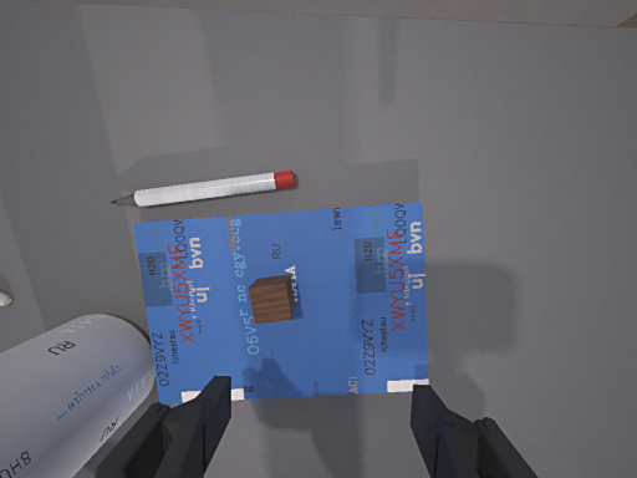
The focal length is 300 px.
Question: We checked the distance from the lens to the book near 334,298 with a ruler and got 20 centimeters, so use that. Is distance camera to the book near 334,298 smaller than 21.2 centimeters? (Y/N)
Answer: Y

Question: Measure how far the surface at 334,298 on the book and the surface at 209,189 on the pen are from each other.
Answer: 11 centimeters

